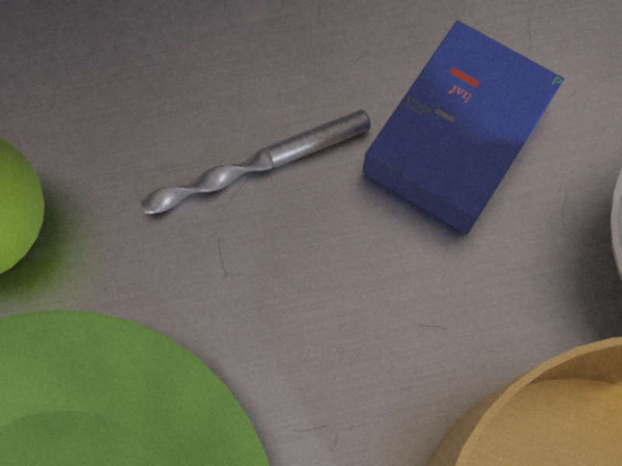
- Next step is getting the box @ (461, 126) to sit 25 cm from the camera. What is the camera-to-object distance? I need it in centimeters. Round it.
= 39
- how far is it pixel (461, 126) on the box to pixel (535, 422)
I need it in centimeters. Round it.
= 15
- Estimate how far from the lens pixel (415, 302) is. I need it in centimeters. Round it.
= 39
